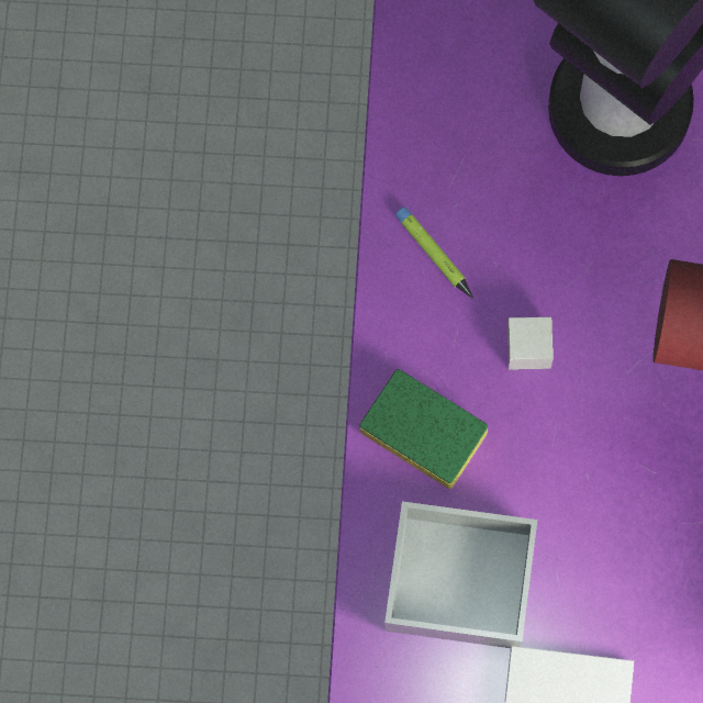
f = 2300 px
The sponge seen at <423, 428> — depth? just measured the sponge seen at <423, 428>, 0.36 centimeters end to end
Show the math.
0.36 centimeters can't be right, so I'll go by the picture.
Actual span ≈ 10.4 cm
Edges: (376, 399), (470, 458)
Span in the image = √((470 - 376)² + (458 - 399)²) = 111 px
Depth = focal length × actual span / span in the image = 2300 × 10.4 / 111 = 215.5 cm
